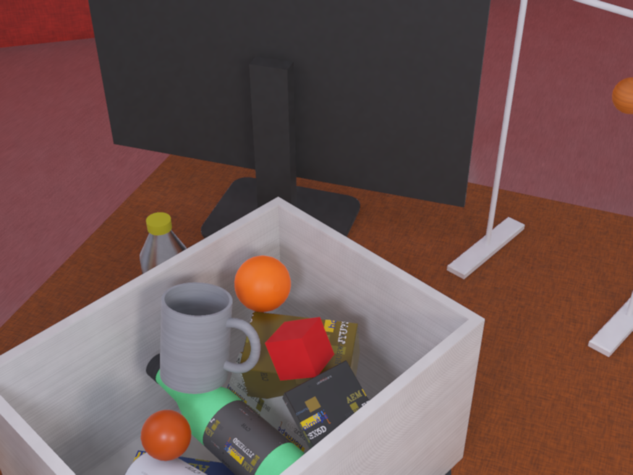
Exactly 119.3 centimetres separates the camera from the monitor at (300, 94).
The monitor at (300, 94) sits 119.3 centimetres from the camera.
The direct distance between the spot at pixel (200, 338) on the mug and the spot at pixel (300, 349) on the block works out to 9.9 centimetres.
